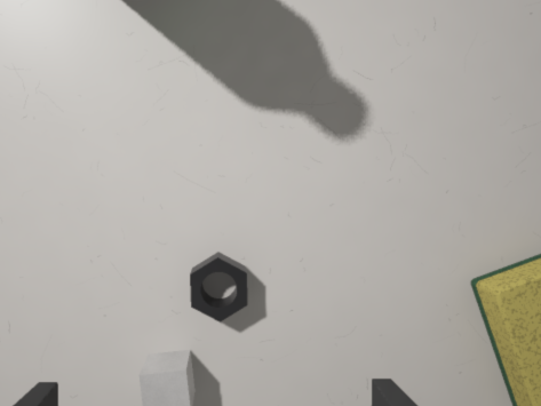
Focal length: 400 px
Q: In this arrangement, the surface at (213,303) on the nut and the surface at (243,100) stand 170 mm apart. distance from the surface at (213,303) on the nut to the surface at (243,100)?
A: 170 mm
